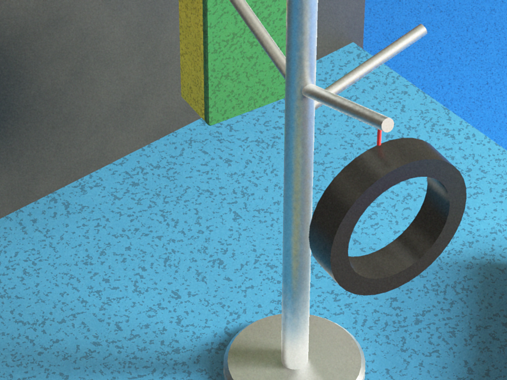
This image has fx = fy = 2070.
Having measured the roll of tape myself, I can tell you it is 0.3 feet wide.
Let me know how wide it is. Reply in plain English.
0.3 feet wide.
